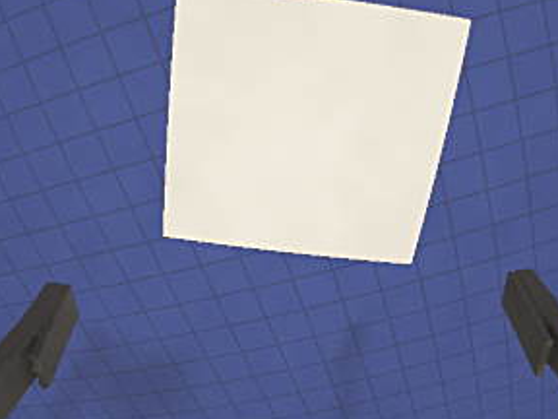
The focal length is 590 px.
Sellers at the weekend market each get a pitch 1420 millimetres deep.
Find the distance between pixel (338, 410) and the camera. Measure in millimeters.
300 millimetres.
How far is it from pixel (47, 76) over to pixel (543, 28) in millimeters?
191 millimetres.
